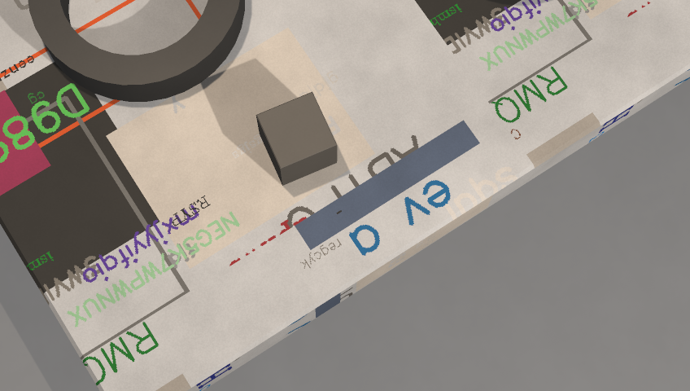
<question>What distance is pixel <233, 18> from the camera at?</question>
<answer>24.4 inches</answer>
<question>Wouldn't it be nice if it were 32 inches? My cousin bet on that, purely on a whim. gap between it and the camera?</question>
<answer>24.4 inches</answer>
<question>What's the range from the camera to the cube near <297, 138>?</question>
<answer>23.5 inches</answer>
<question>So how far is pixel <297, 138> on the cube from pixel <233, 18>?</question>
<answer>2.9 inches</answer>
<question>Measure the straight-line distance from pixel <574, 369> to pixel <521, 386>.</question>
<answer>2.6 inches</answer>
